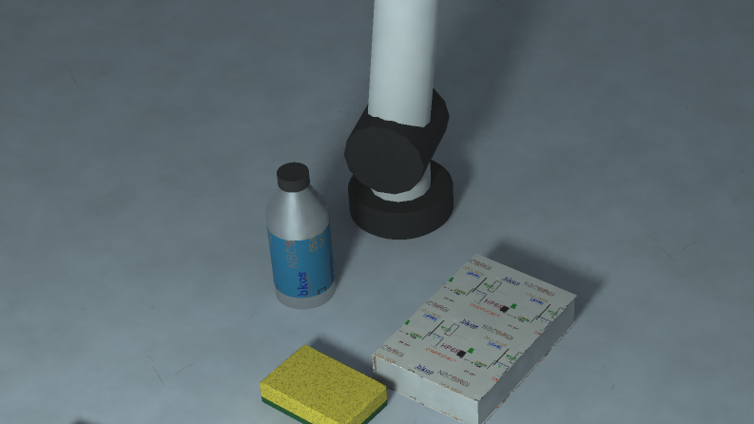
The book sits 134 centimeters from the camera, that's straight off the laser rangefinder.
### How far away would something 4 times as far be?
536 centimeters.

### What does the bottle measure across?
5 centimeters.

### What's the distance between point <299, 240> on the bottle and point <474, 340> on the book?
16 centimeters.

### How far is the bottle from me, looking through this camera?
136 centimeters.

